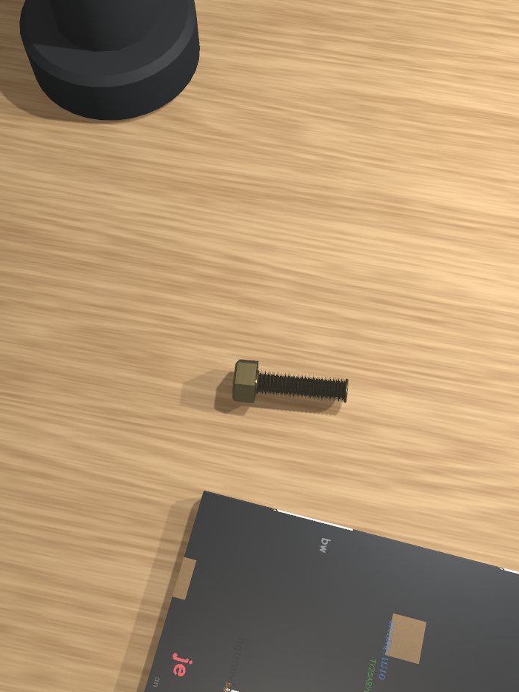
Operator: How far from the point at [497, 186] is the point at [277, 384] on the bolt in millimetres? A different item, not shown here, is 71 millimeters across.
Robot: 169 millimeters
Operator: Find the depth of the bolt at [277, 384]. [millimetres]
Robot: 395 millimeters
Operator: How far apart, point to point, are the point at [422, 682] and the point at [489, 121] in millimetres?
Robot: 298 millimeters
